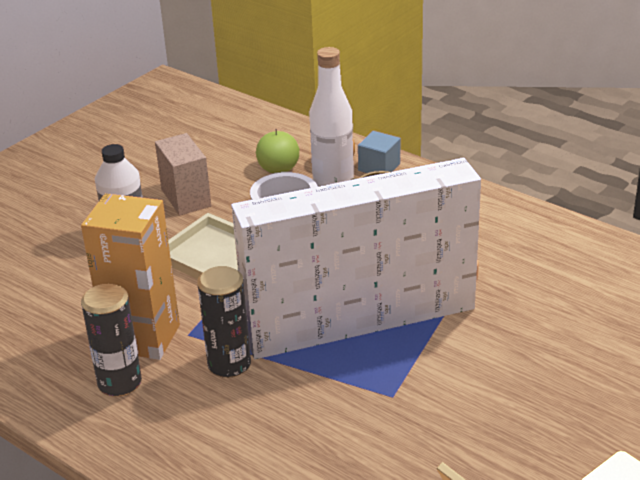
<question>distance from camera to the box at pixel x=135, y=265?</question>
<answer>Depth: 1.35 meters.</answer>
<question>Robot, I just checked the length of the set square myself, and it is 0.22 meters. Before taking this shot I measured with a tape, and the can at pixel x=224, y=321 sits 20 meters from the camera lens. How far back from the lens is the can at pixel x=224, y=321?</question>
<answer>About 1.35 meters, going by the photo. Is 20 meters a typo?</answer>
